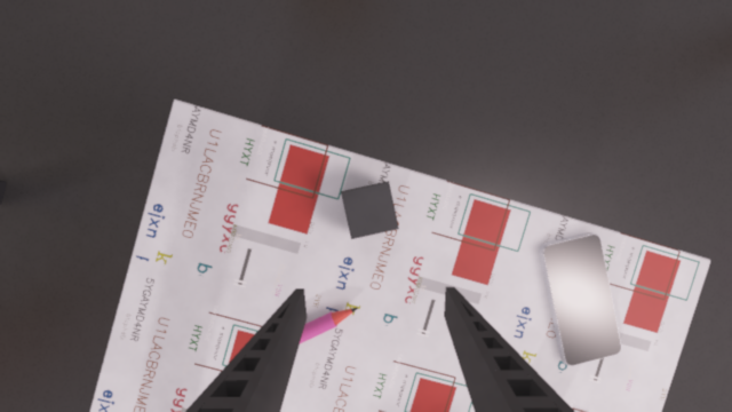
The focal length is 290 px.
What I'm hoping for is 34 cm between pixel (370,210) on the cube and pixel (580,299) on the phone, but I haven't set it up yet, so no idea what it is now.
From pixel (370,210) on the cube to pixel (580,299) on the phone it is 27.9 cm.
